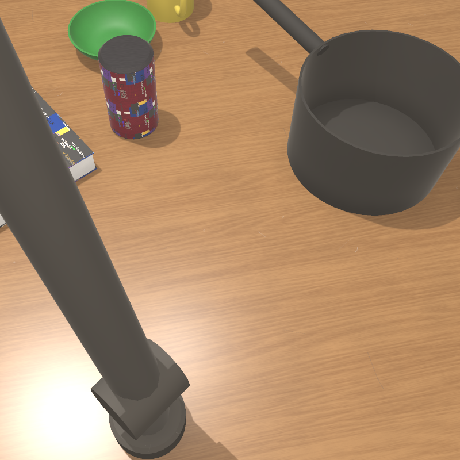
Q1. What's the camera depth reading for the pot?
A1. Around 768mm.

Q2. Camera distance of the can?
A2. Around 669mm.

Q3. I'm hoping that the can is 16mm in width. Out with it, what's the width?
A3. Around 62mm.

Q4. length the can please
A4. Around 131mm.

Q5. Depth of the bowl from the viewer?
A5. Around 868mm.

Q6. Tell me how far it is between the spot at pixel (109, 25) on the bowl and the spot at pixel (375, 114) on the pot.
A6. Around 418mm.

